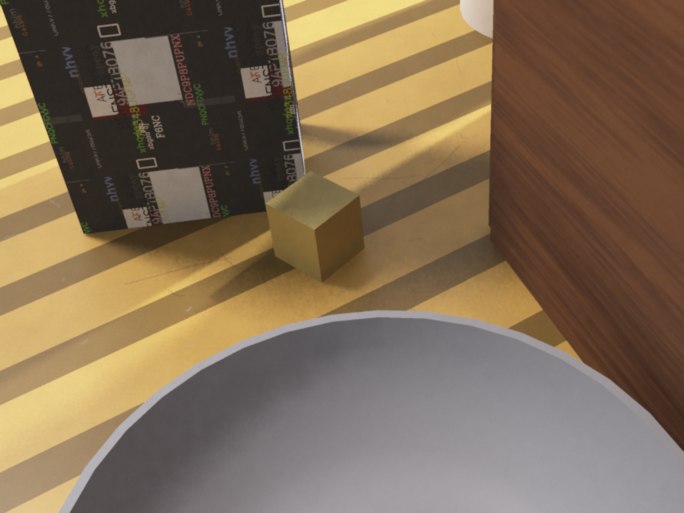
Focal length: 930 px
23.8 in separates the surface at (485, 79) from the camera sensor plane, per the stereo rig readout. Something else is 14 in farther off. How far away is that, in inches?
37.8 in

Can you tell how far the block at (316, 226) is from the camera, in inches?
17.9 in

